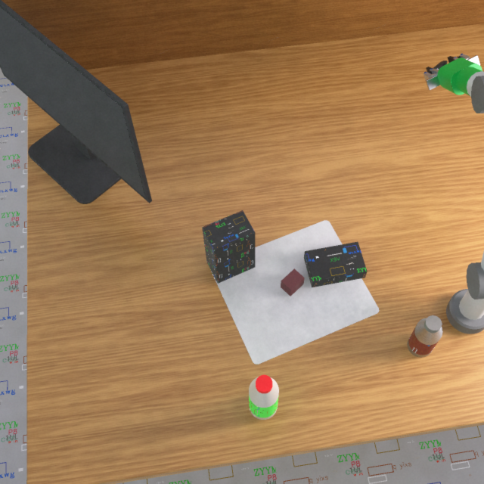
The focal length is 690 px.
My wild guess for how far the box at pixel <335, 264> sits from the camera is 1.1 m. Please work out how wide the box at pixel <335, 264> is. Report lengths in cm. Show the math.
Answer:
Distance ≈ 143.4 cm
Endpoints: (332, 246), (338, 282)
Apparent size = √((338 − 332)² + (282 − 246)²) = 36 px
True size = distance × apparent size / focal length = 143.4 × 36 / 690 = 7.5 cm
